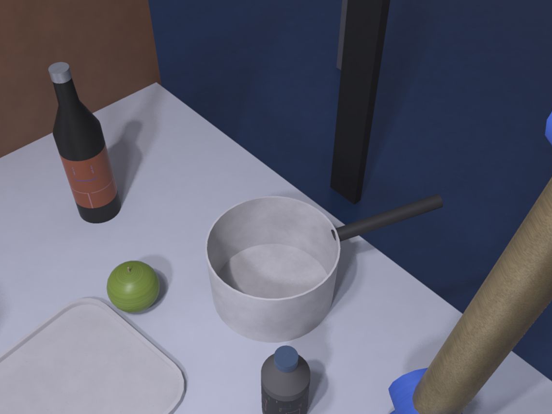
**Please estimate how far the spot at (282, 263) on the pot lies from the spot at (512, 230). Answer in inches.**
58.6 inches

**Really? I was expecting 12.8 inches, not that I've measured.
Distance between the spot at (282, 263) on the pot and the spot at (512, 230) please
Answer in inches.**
58.6 inches

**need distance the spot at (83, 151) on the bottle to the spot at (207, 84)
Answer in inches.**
76.7 inches

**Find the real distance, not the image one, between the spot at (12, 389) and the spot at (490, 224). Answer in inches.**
72 inches

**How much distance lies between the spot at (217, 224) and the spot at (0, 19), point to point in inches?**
21 inches

